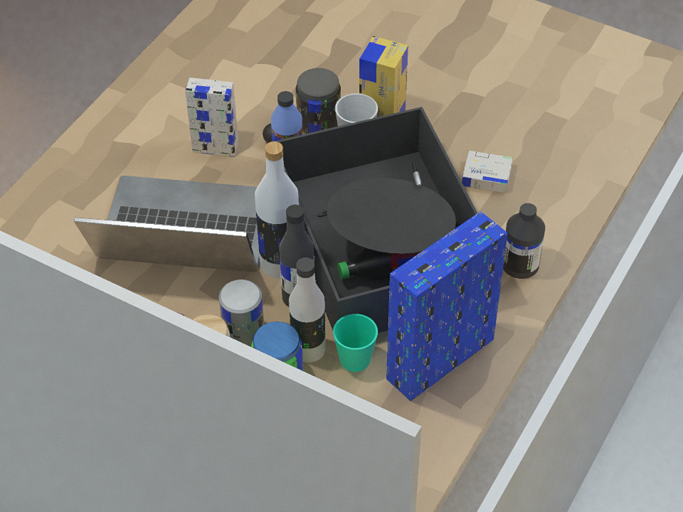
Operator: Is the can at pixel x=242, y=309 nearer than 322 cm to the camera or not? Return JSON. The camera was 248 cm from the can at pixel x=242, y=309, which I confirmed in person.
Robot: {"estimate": true}
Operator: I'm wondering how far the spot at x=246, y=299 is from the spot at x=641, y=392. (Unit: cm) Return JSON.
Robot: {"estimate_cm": 121}
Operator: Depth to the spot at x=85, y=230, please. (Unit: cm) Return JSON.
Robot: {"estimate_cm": 256}
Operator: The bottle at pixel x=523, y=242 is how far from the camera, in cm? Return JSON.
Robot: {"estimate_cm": 259}
